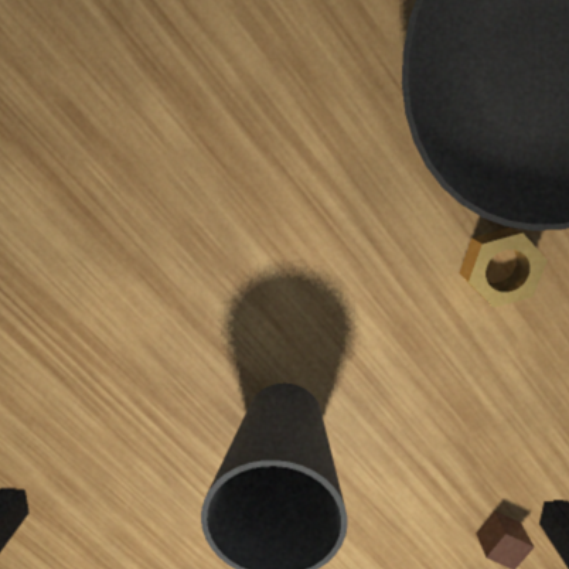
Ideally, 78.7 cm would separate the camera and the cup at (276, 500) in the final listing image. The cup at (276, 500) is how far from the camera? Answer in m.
0.295 meters
